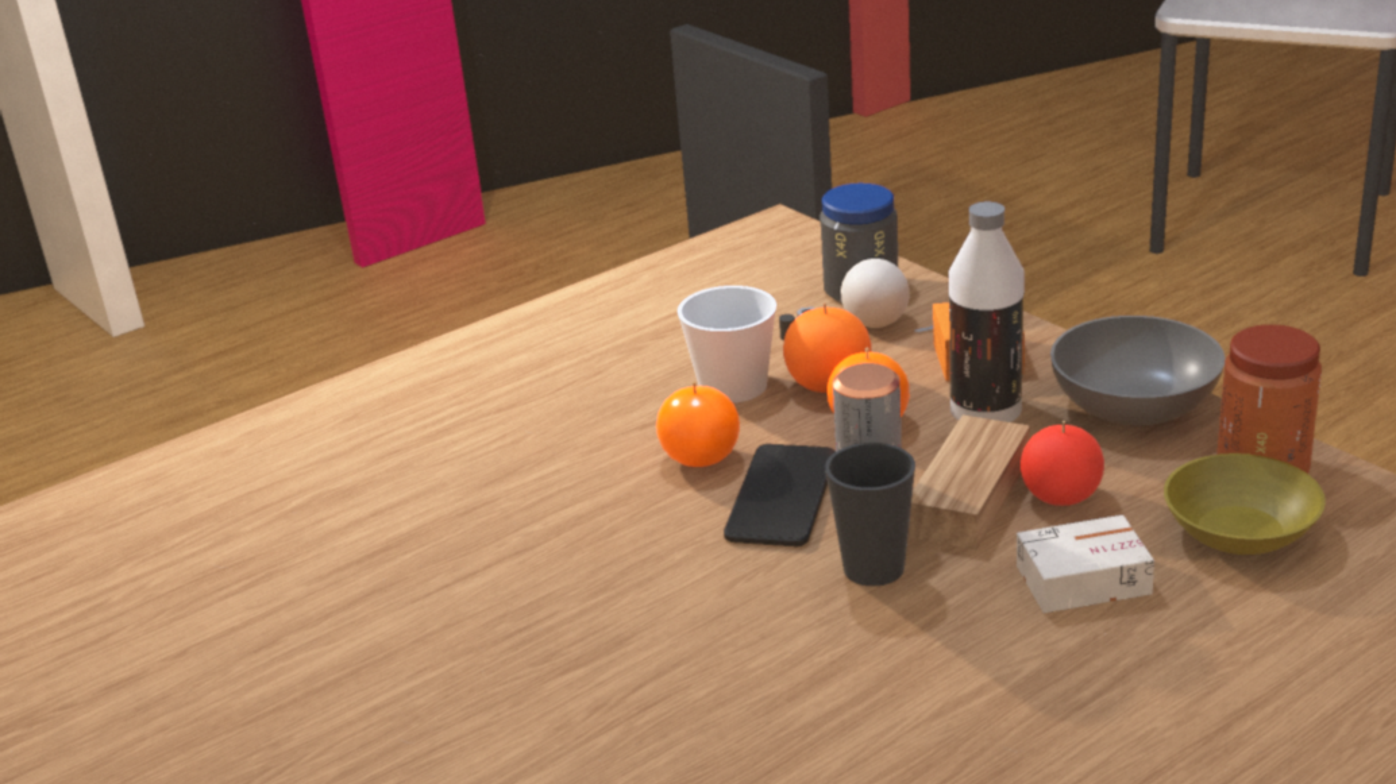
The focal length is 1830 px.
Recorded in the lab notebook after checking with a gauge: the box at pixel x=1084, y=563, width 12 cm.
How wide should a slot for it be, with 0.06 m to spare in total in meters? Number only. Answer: 0.18
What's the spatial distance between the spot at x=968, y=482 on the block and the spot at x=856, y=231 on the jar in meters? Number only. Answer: 0.49
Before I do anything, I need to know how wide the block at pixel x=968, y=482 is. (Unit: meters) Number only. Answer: 0.08
